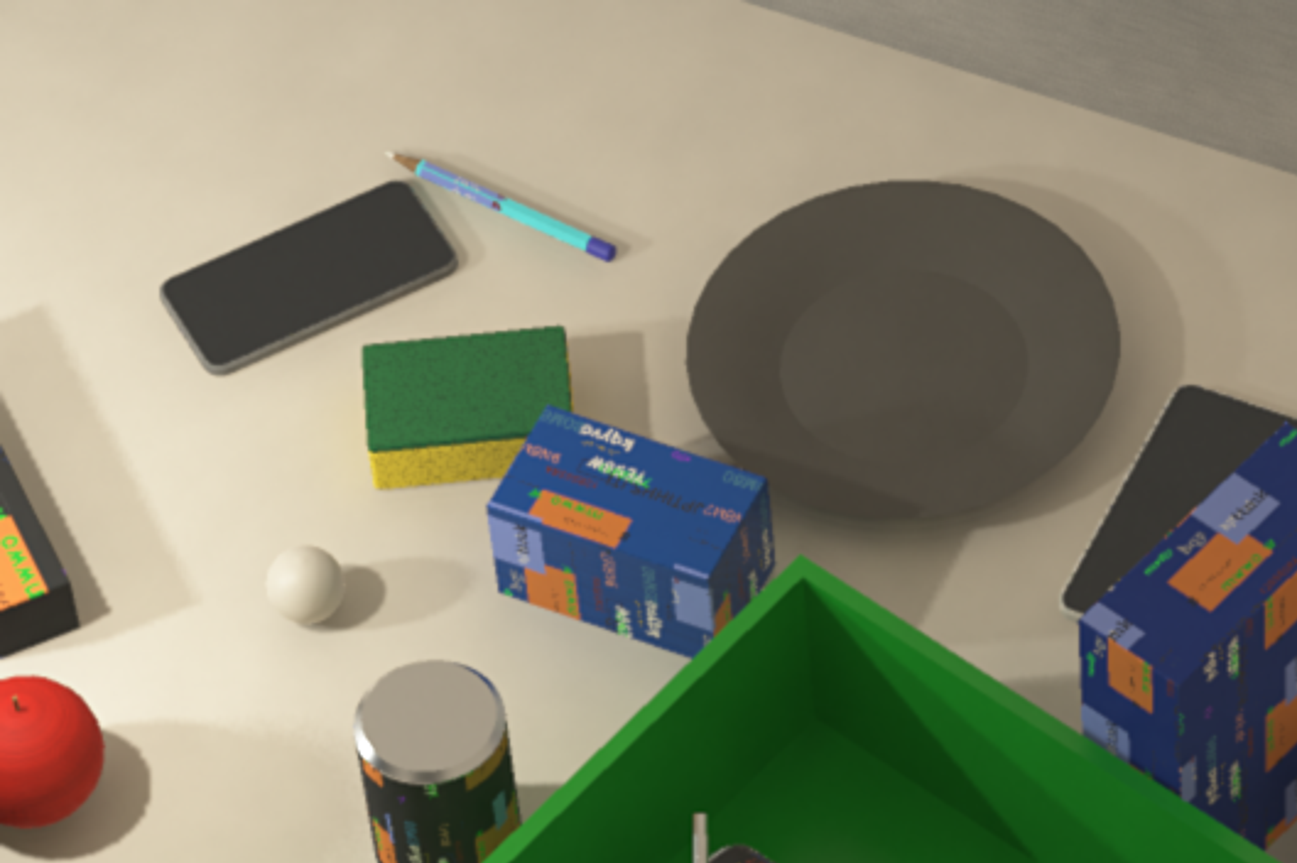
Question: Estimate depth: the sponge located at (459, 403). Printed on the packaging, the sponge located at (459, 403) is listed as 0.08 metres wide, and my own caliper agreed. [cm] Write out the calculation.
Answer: Real size ≈ 8.0 cm (given)
Edge pixels: (461, 337), (475, 478)
Apparent size = √((475 - 461)² + (478 - 337)²) = 142 px
Focal length ≈ 7310 px
Distance from the camera = focal length · real size / apparent size = 7310 · 8.0 / 142 = 411.8 cm
